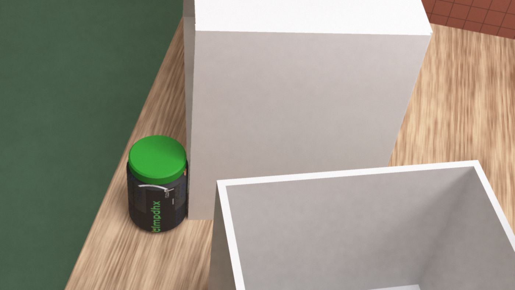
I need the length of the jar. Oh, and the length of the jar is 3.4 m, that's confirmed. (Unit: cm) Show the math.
3.4 m can't be right, so I'll go by the picture.
Distance from the camera ≈ 88.6 cm
Opposite edges: (157, 135), (157, 232)
Size in the image = 232 − 135 = 97 px
Focal length ≈ 750 px
Real size = distance from the camera × size in the image ÷ focal length = 88.6 × 97 ÷ 750 = 11.5 cm
